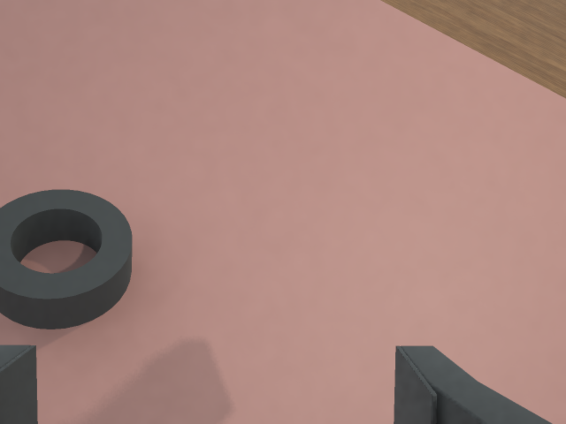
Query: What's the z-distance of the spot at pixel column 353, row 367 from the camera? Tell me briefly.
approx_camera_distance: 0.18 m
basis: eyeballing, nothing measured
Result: That's 0.22 m.
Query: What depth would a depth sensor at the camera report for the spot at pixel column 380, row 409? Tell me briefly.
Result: About 0.21 m.
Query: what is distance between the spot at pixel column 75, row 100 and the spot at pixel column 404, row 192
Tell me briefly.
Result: Just about 0.183 m.
